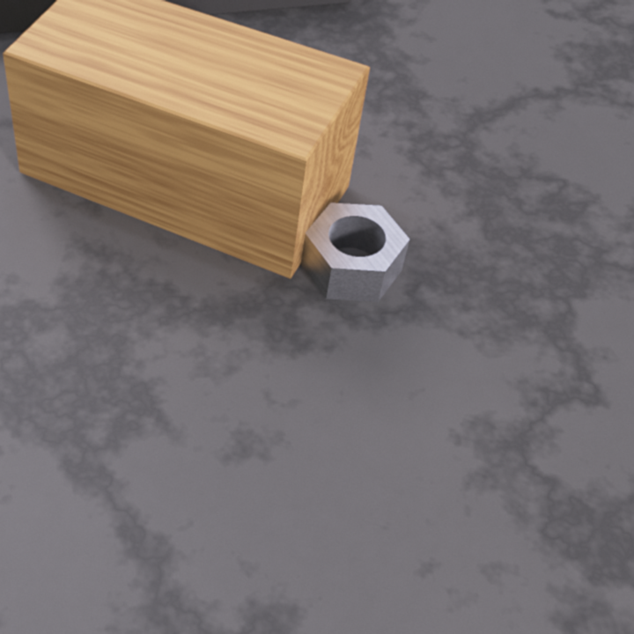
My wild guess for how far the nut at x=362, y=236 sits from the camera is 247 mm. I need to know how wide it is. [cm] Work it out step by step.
Depth ≈ 30.8 cm
Edges: (303, 249), (405, 255)
Apparent span = √((405 - 303)² + (255 - 249)²) = 102 px
Focal length ≈ 1090 px
Physical span = depth × apparent span / focal length = 30.8 × 102 / 1090 = 2.9 cm
